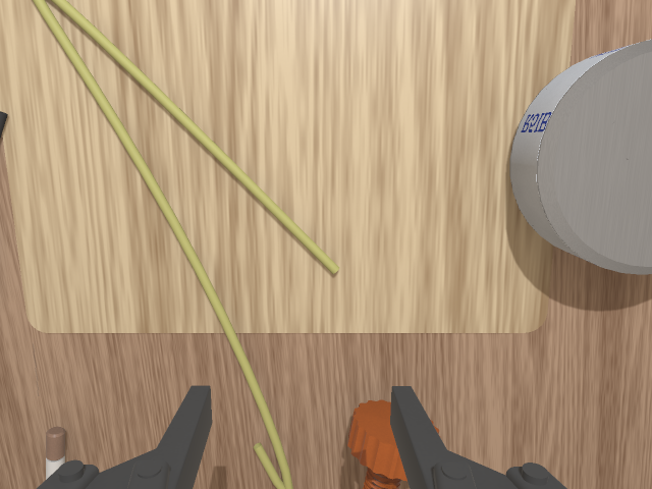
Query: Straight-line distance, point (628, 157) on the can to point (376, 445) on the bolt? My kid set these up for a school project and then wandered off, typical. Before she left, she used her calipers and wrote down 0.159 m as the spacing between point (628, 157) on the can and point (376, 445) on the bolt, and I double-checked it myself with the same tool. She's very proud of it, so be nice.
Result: It comes to 0.159 m.
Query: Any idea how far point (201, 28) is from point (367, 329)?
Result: Straight line: 0.165 m.
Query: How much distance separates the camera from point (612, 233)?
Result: The camera is 0.21 m from point (612, 233).
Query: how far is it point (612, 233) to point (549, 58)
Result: It comes to 0.084 m.
